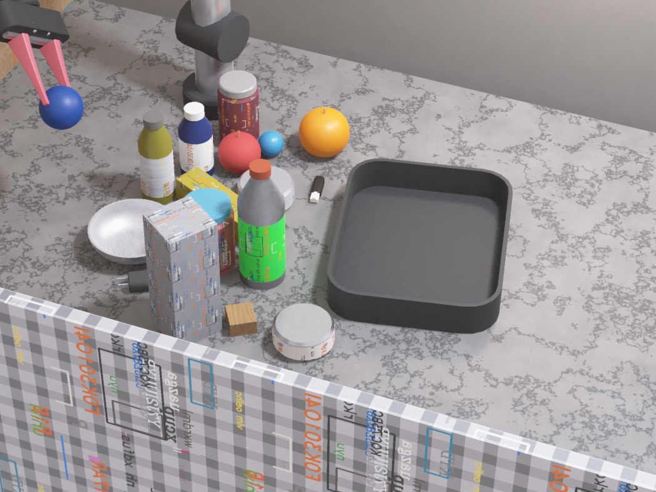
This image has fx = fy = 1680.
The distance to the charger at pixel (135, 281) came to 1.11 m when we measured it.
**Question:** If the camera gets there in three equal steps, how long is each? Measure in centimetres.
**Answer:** 37

